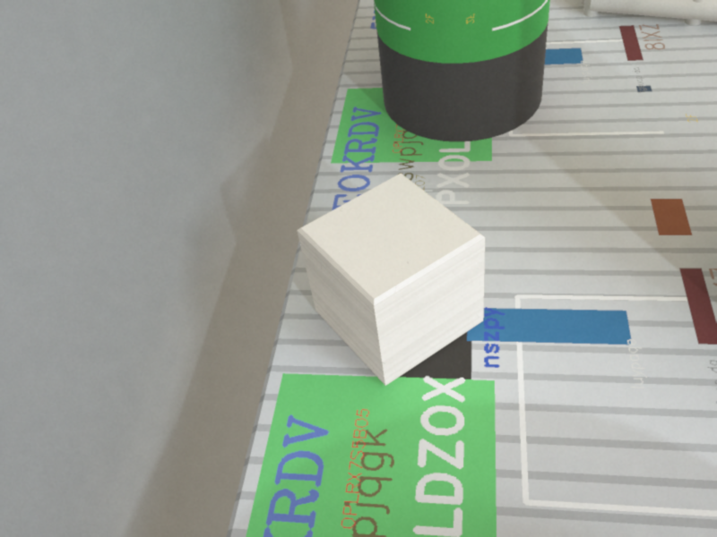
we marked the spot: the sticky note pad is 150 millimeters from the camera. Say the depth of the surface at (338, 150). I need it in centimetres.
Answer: 33.5cm
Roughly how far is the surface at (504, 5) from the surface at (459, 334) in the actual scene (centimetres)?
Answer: 13.2cm
